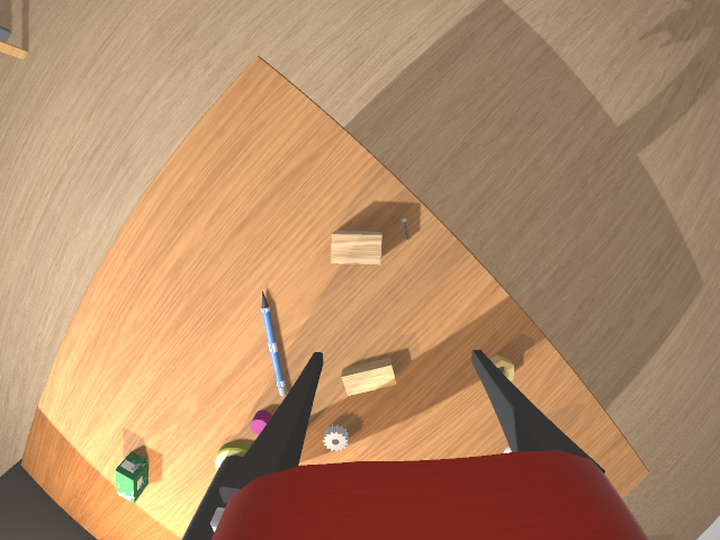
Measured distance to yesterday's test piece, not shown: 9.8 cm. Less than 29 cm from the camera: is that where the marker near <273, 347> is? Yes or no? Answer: No
